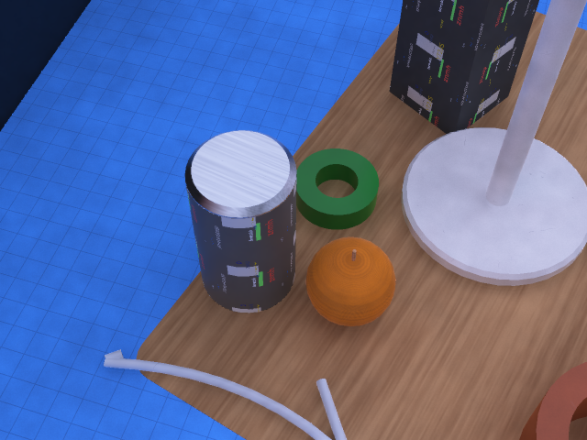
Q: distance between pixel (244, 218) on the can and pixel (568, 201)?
26.9 centimeters.
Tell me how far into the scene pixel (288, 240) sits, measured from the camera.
49.8 centimeters.
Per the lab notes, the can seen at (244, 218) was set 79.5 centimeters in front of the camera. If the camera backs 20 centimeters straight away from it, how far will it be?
99.5 centimeters.
